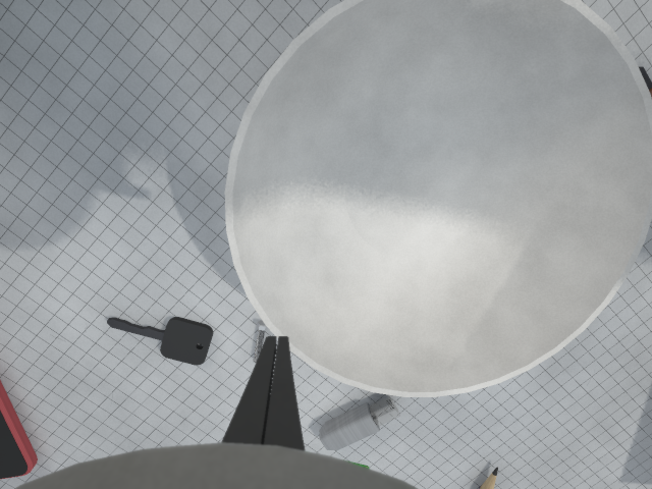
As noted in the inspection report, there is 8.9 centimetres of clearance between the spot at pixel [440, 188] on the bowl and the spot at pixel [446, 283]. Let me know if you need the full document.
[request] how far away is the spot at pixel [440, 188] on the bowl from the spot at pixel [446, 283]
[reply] The stated value is 8.9 centimetres.
